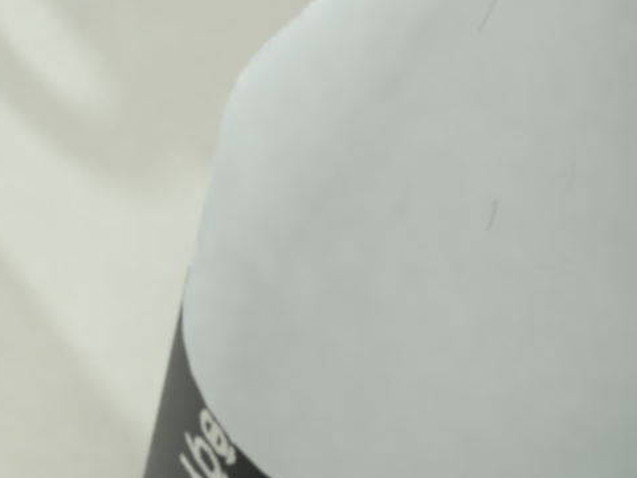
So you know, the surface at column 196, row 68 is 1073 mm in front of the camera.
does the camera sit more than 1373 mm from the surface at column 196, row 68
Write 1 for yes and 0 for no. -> 0
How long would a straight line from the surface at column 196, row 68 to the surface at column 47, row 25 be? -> ~41 mm
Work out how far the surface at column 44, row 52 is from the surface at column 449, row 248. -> ~387 mm
